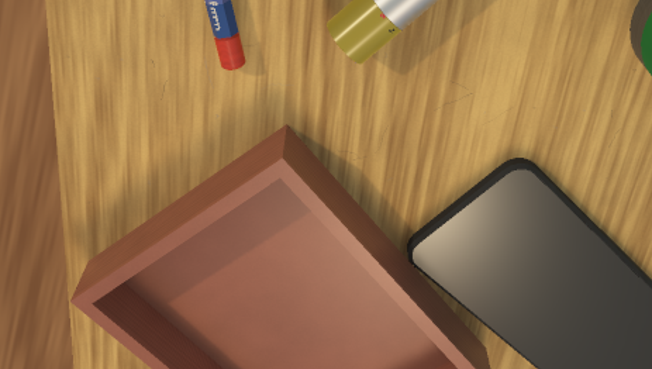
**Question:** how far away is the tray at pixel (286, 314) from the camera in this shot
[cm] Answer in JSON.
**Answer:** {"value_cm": 40}

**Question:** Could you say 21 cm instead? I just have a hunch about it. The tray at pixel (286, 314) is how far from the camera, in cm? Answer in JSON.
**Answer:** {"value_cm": 40}

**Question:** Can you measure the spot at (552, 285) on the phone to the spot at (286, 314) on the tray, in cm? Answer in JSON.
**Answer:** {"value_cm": 12.9}

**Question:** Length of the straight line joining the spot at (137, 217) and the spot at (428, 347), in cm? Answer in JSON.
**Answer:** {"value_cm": 15.7}

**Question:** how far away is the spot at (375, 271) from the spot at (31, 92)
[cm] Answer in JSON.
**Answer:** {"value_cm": 16.2}

